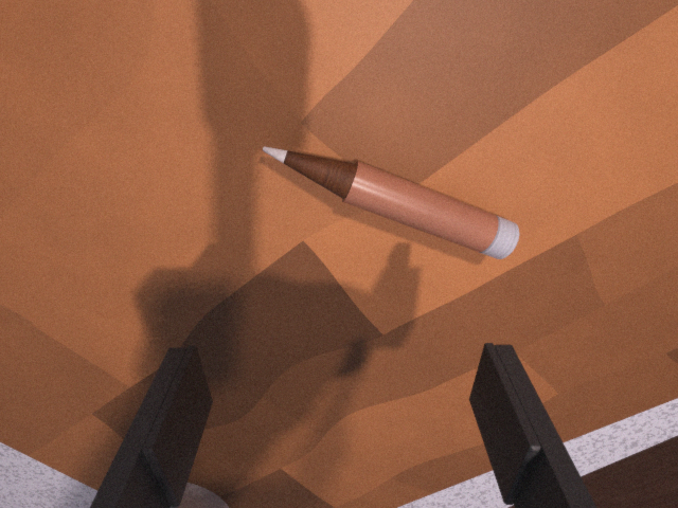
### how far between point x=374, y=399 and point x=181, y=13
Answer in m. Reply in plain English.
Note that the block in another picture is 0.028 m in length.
I get 0.208 m.

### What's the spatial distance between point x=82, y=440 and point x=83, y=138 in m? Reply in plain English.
The distance is about 0.207 m.

